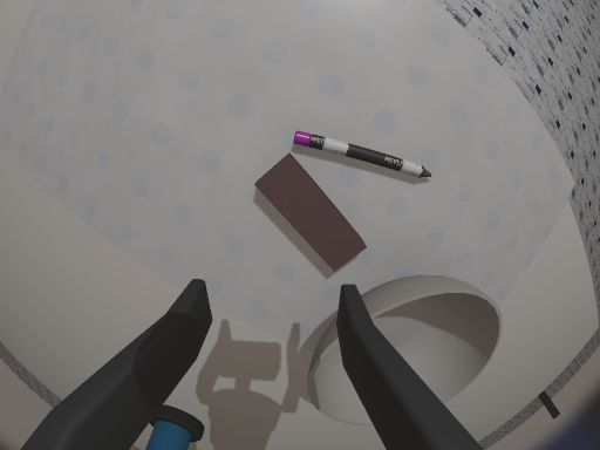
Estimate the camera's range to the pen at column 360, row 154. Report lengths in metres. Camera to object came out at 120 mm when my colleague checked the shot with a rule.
0.12 metres.
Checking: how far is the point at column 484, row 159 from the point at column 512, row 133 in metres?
Around 0.032 metres.
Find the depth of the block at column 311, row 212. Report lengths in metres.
Around 0.125 metres.
